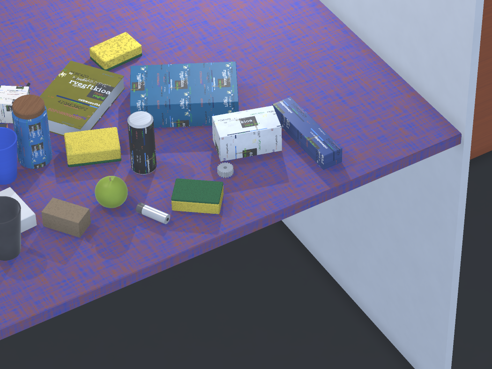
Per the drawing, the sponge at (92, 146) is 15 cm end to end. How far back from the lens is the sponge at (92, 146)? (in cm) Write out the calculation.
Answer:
True size ≈ 15.0 cm (given)
Edge pixels: (66, 150), (119, 143)
Apparent size = sqrt((119 - 66)^2 + (150 - 143)^2) = 53 px
Focal length ≈ 1760 px
Depth = focal length * true size / apparent size = 1760 * 15.0 / 53 = 498.1 cm
